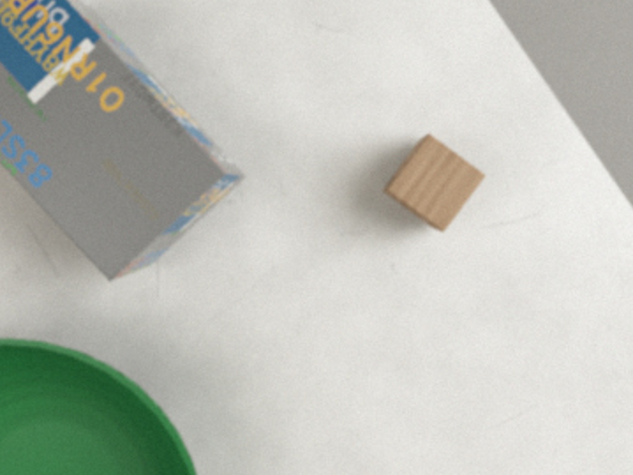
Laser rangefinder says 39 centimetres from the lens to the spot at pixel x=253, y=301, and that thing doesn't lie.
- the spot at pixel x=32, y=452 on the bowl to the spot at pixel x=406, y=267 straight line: 27 centimetres
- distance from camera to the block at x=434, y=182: 34 centimetres
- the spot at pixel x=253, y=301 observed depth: 39 centimetres
